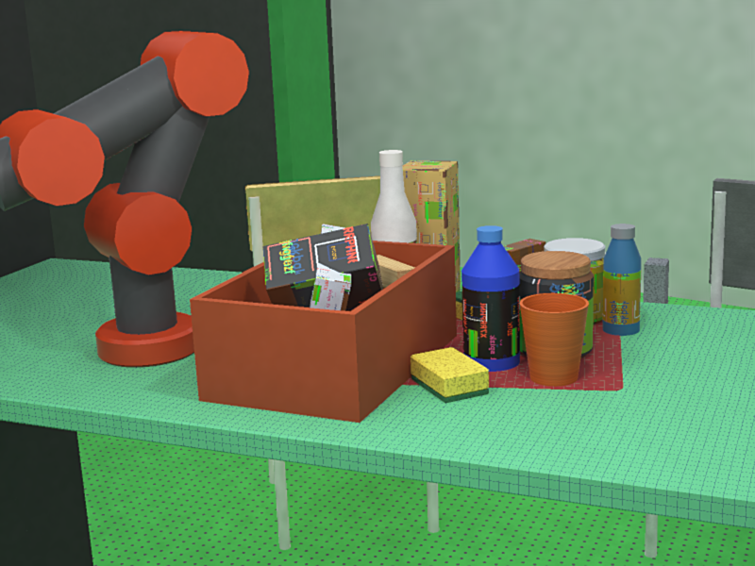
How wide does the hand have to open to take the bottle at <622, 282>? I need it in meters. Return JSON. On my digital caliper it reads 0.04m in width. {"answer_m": 0.04}
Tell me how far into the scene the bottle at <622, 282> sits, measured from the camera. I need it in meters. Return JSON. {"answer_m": 1.25}
